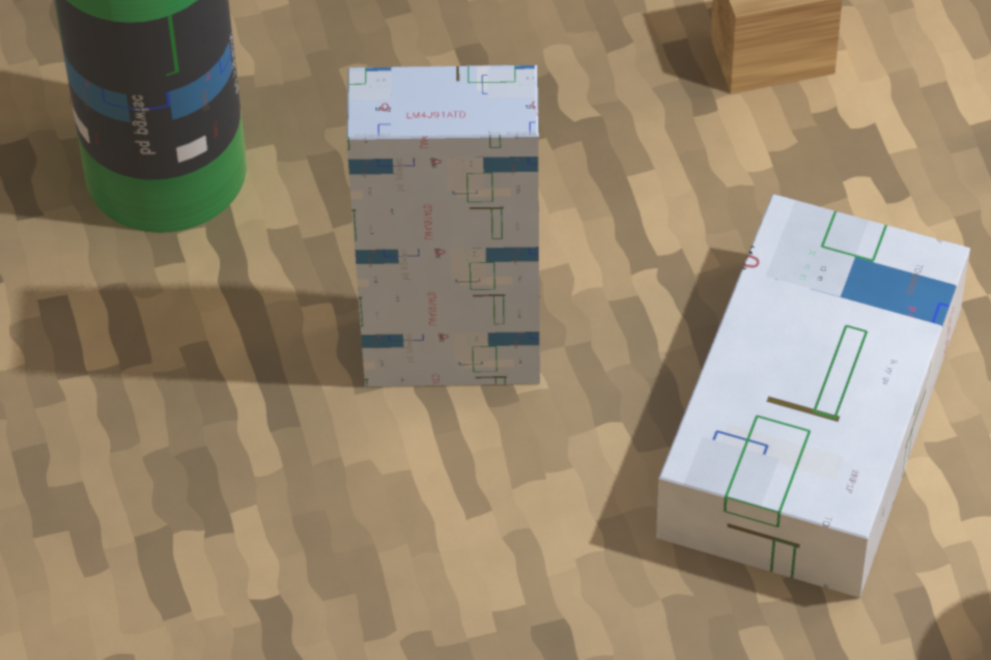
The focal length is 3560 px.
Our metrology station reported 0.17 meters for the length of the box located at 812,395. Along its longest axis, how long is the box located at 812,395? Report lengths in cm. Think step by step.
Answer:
True size = 17.0 cm (from the question)
There's nothing to calculate: the length is 17.0 cm.
